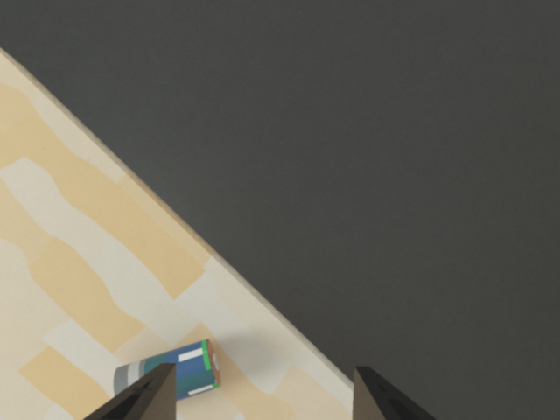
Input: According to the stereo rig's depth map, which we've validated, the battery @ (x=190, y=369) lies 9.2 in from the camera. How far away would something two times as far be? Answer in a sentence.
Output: It works out to 18.4 in.
